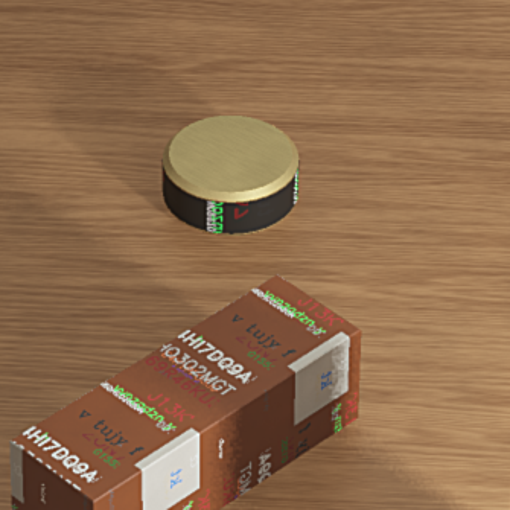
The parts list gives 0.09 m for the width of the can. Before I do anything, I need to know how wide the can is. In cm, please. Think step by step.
True span = 9.0 cm (as stated)
There's nothing to calculate: the width is 9.0 cm.
